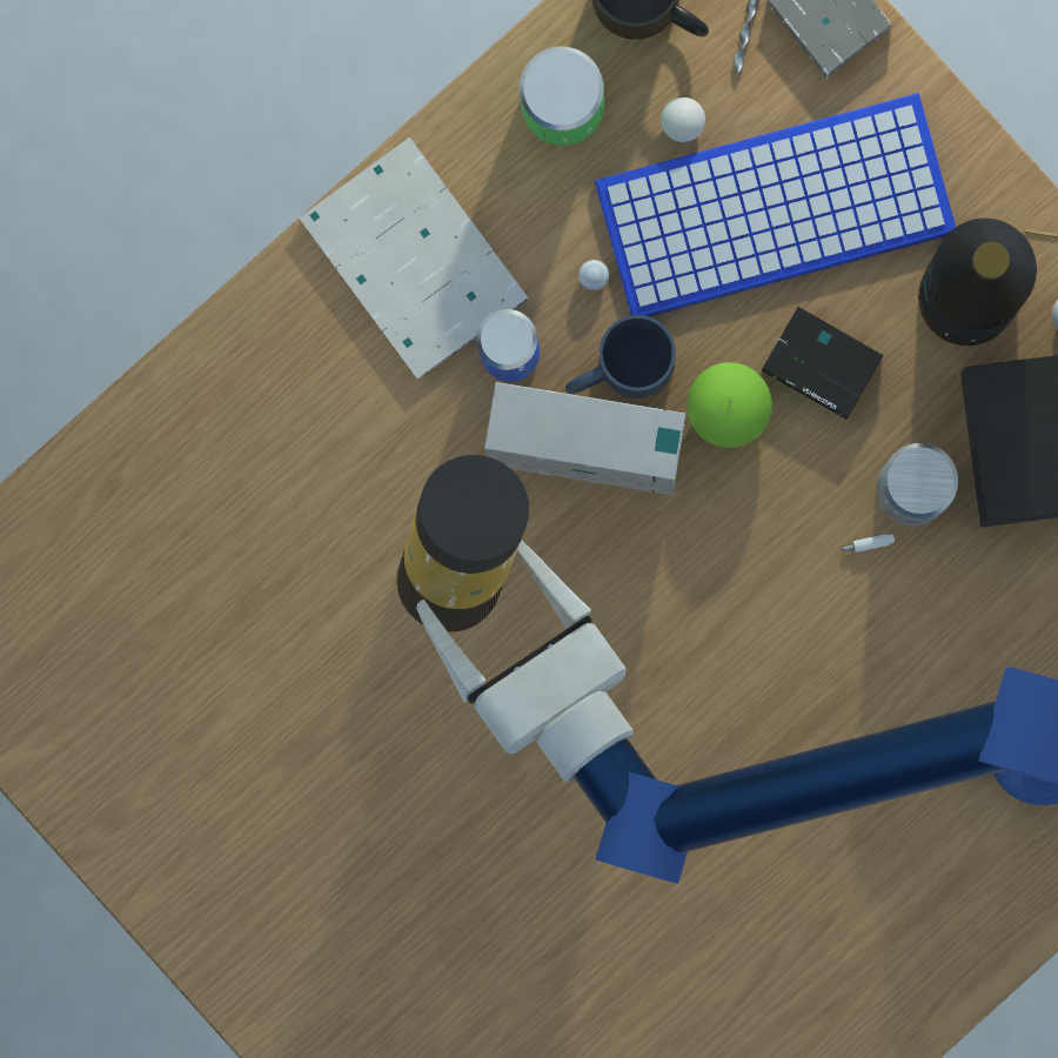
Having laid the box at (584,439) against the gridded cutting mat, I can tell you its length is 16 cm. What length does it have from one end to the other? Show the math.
Real size ≈ 16.0 cm, as given
Answer: 16.0 cm
